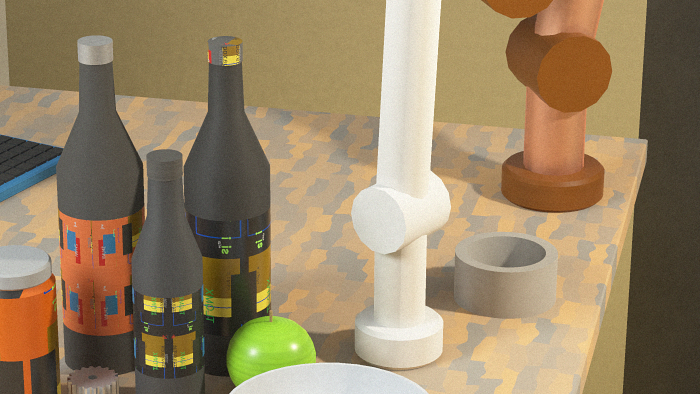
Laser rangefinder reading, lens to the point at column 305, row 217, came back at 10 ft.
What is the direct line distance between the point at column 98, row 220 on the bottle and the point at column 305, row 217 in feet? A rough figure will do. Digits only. 2
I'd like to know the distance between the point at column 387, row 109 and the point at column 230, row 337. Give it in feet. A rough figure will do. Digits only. 1
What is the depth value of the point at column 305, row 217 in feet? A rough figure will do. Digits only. 10
